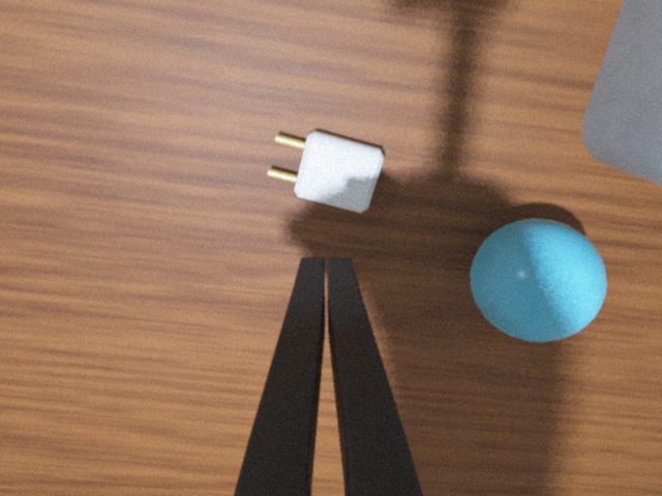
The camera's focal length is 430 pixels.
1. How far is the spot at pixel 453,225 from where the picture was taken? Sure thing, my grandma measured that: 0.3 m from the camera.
0.3 m
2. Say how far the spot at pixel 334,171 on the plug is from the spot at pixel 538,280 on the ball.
approximately 0.134 m
